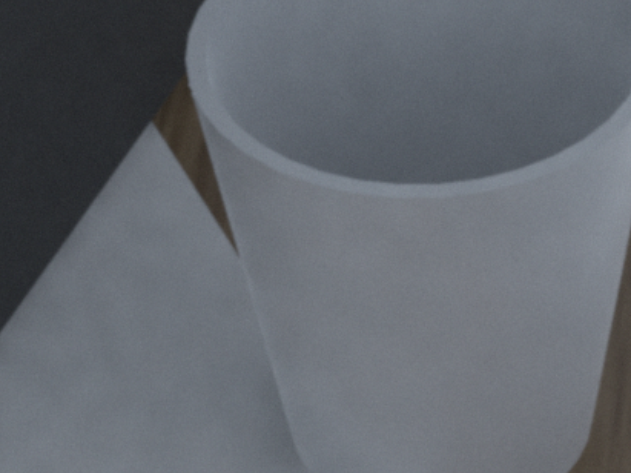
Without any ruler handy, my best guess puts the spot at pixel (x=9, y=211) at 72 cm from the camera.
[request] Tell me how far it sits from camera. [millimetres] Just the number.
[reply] 530
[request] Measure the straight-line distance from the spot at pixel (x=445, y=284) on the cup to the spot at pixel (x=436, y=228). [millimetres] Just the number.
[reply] 13
